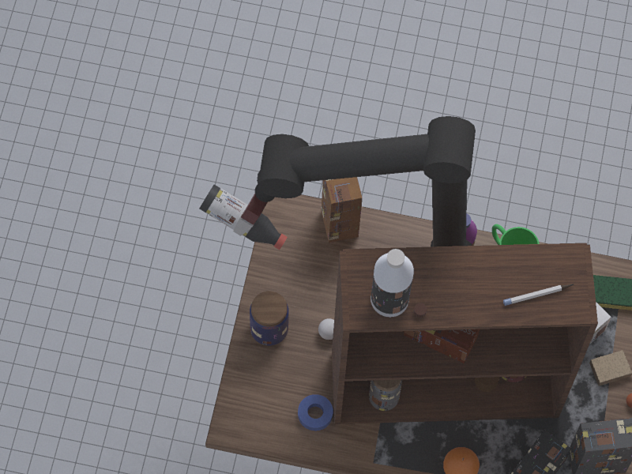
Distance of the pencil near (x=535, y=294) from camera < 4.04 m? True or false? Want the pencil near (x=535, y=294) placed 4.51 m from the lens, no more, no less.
True

